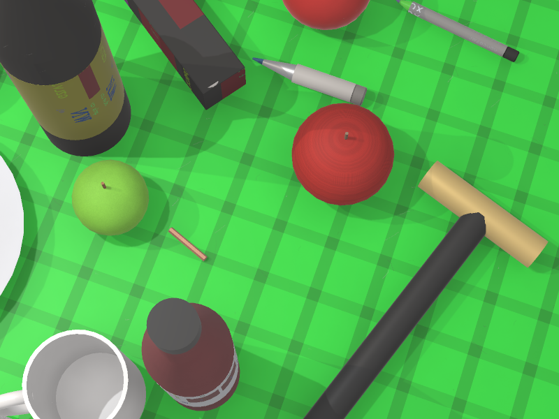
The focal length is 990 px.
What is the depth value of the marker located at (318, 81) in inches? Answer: 32.8 inches.
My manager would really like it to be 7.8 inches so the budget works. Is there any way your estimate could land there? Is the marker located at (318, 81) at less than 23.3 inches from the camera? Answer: No
